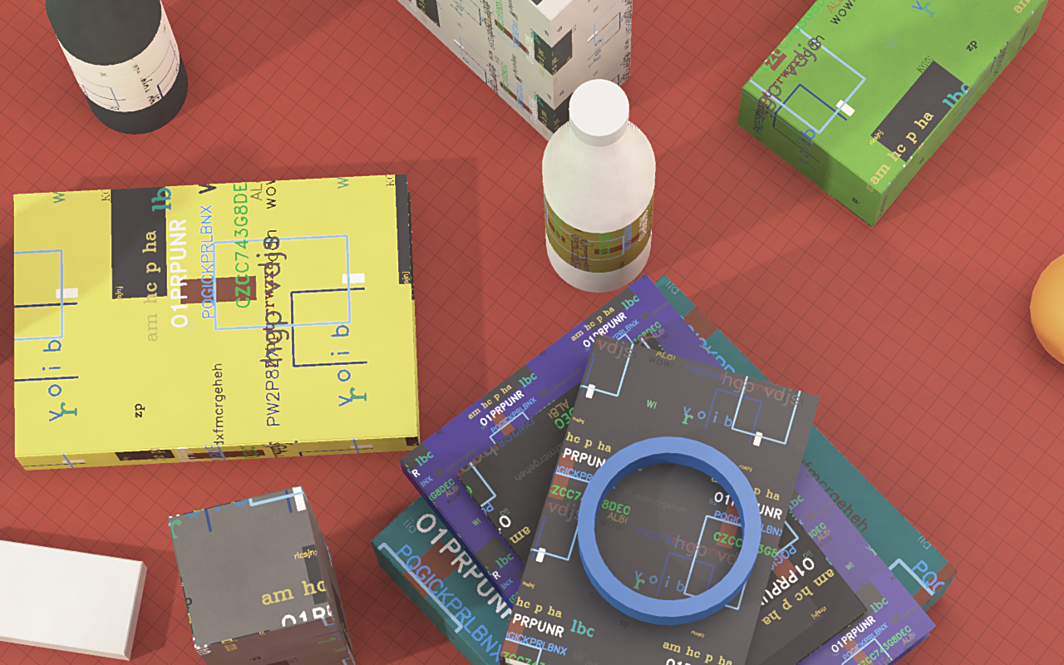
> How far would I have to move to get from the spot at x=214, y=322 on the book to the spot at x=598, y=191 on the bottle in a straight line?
Approximately 25 cm.
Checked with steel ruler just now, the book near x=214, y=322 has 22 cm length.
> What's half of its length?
11 cm.
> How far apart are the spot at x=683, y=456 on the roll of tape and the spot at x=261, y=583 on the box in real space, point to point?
Approximately 22 cm.
